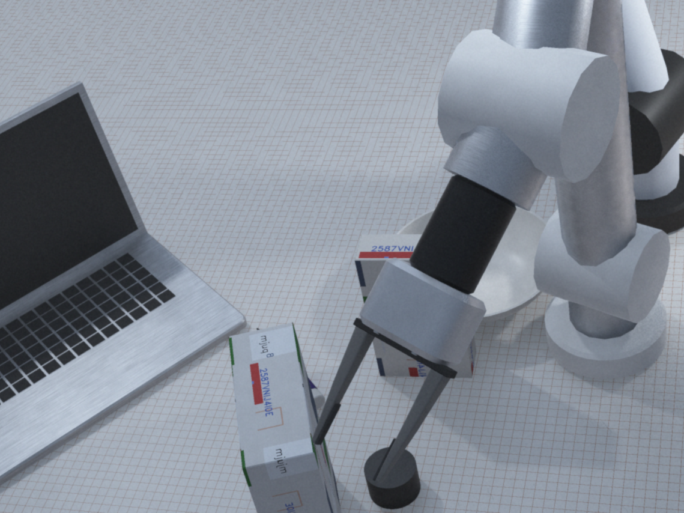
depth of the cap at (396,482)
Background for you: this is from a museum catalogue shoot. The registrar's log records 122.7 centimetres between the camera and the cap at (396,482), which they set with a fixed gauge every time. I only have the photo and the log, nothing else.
122.7 centimetres
